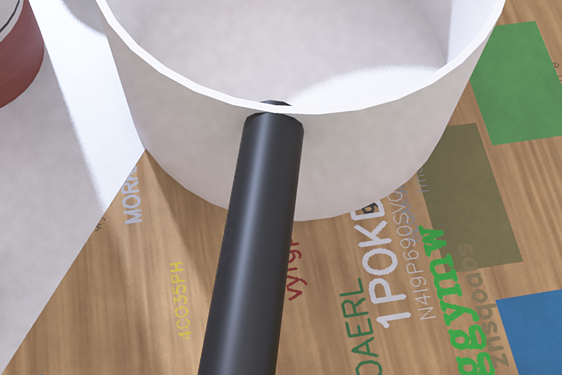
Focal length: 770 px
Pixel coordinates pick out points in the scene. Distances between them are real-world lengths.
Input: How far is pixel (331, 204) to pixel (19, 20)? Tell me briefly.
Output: Approximately 166 mm.
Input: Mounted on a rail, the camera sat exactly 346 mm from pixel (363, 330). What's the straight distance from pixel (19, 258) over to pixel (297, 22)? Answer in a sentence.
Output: I get 190 mm.
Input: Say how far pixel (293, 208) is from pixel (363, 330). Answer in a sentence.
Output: I get 104 mm.
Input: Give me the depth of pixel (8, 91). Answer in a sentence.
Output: The depth is 388 mm.
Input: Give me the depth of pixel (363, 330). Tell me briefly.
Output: Depth: 346 mm.
